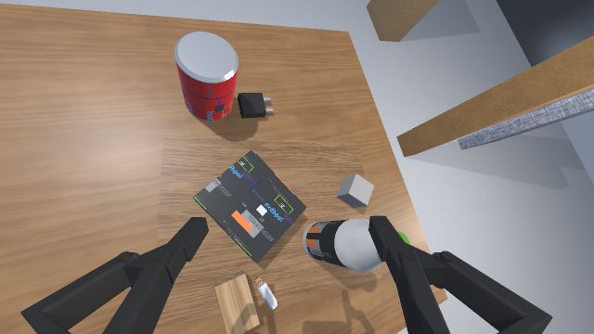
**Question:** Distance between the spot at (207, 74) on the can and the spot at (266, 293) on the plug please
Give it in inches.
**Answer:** About 11.8 in.

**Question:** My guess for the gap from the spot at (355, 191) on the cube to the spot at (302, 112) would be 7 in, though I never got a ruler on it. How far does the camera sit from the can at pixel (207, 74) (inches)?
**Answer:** About 10.2 in.

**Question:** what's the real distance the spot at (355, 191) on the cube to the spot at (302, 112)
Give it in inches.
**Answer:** About 7.2 in.

